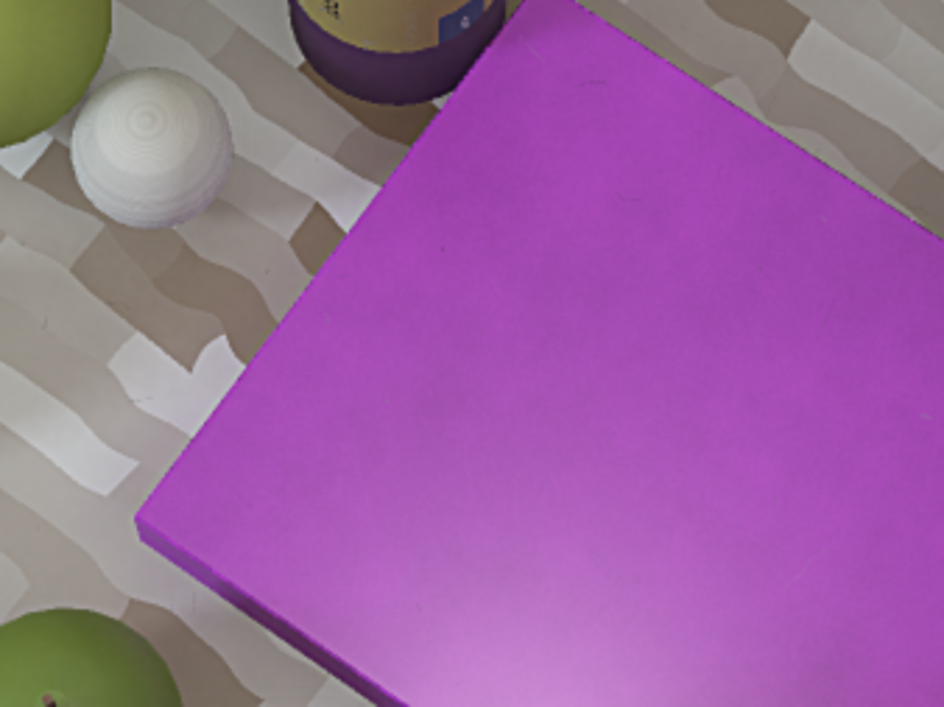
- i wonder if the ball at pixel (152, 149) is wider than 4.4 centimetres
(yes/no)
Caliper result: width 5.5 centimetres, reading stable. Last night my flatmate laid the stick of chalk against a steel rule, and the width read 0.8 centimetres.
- Yes.
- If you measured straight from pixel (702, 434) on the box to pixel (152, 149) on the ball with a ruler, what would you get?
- It comes to 21.6 centimetres.
